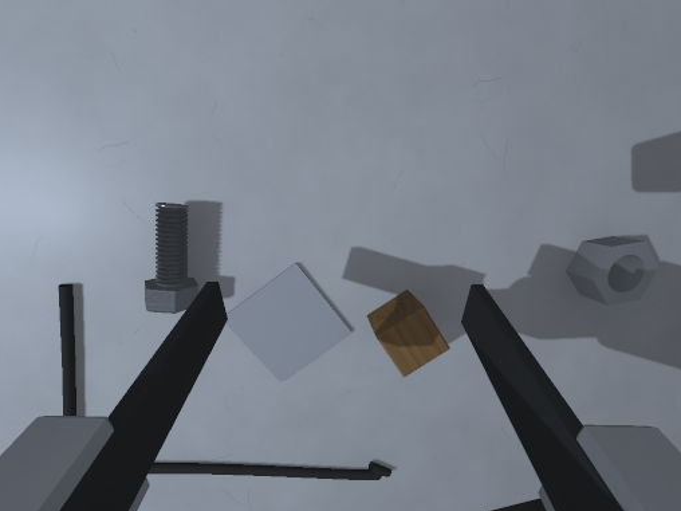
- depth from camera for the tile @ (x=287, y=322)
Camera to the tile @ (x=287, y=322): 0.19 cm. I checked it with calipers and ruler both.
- About 0.186 m, going by the photo. Is 0.19 cm a typo?
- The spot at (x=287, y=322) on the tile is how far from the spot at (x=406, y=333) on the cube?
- 0.075 m
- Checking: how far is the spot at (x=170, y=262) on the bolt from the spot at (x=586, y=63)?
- 0.264 m
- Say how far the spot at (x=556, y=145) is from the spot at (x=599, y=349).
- 0.154 m
